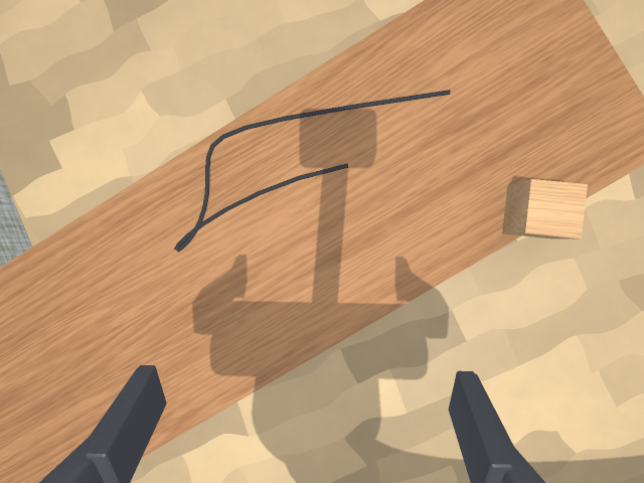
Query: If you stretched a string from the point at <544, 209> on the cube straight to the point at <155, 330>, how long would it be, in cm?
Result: 32.6
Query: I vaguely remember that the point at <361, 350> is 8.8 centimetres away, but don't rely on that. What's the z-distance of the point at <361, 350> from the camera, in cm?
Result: 31.9
